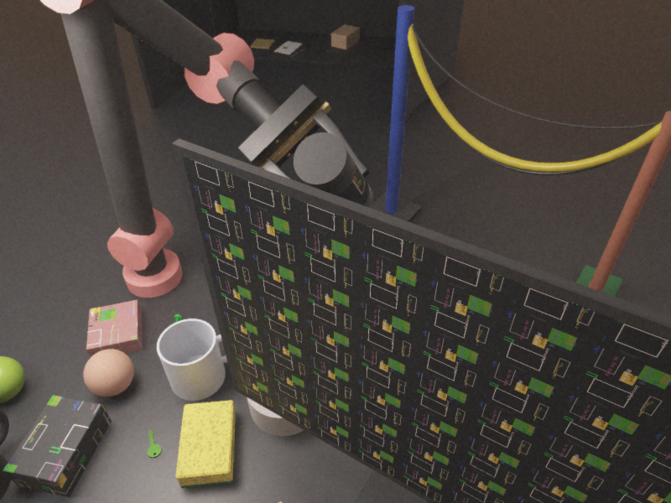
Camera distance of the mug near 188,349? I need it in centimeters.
Roughly 81.9 centimetres
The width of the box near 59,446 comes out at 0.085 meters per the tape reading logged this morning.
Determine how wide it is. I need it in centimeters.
8.5 centimetres
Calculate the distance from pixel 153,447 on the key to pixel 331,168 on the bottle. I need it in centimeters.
Roughly 44.8 centimetres
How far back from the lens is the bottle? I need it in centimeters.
Roughly 57.7 centimetres
